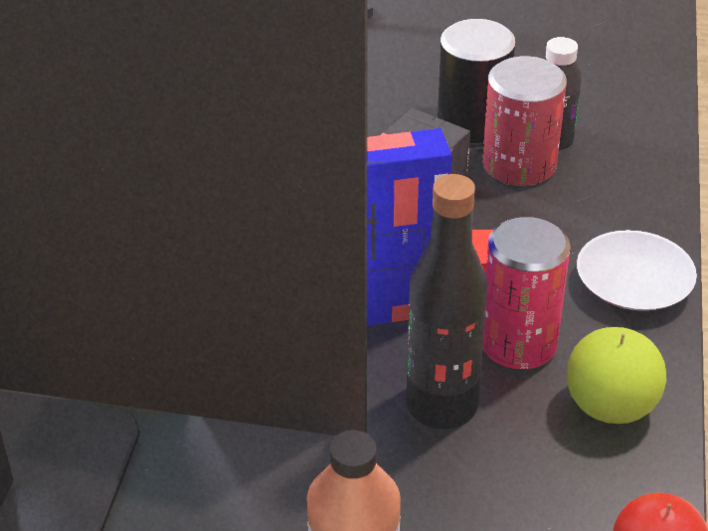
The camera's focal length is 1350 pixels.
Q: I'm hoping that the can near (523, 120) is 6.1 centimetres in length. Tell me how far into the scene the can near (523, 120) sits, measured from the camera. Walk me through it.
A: Actual span ≈ 12.5 cm
Edge pixels: (519, 184), (529, 57)
Span in pixels = √((529 − 519)² + (184 − 57)²) = 127 px
Distance from the camera = focal length × actual span / span in pixels = 1350 × 12.5 / 127 = 132.9 cm
